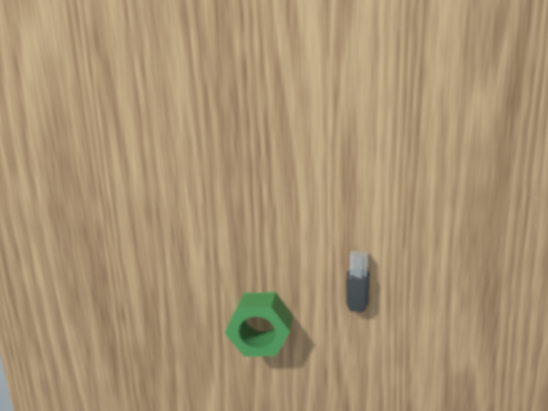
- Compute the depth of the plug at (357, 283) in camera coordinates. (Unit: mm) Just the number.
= 401
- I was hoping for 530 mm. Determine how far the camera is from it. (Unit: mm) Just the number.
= 401
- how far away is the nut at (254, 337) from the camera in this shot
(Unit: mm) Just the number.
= 432
